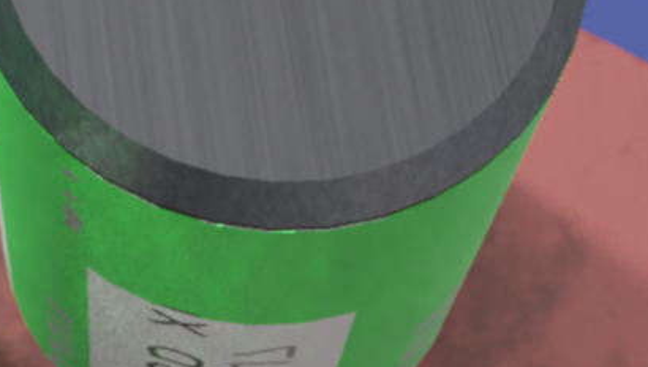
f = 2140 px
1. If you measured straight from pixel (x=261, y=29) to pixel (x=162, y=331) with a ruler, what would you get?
Around 55mm.
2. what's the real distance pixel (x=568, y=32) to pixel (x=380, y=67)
Around 23mm.
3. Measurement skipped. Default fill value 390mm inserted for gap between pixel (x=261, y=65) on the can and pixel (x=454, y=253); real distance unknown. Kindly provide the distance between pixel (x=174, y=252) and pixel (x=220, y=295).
Around 13mm.
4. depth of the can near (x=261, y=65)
Around 241mm.
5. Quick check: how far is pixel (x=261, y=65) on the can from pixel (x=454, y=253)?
Around 49mm.
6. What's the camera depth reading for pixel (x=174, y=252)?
Around 251mm.
